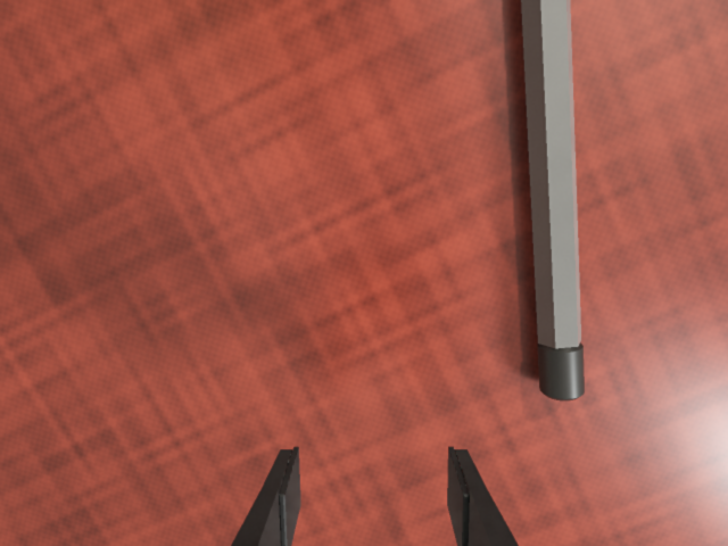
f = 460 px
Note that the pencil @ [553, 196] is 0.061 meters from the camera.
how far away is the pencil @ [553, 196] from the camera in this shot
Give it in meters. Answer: 0.061 meters.
